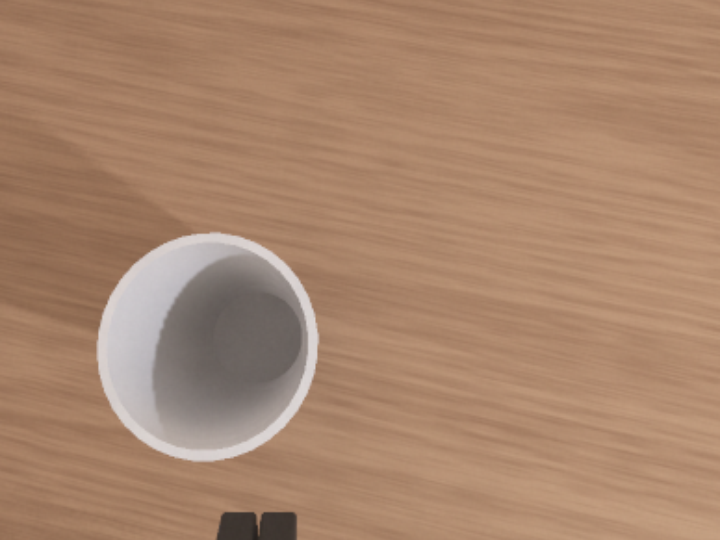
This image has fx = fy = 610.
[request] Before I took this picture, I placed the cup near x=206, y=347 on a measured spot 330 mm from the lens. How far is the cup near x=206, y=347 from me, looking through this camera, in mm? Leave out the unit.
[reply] 330
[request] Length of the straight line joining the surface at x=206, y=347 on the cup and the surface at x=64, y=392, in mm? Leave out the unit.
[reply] 91
